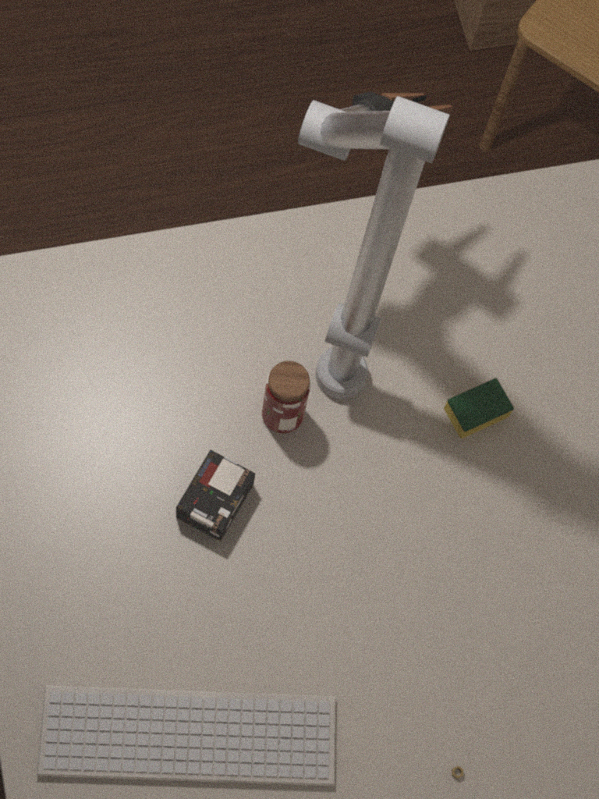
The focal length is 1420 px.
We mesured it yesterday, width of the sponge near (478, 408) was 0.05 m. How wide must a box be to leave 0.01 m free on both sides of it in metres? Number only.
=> 0.07
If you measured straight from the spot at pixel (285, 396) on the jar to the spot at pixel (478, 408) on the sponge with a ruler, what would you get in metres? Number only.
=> 0.26
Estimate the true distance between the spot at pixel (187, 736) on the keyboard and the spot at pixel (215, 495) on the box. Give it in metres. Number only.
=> 0.27
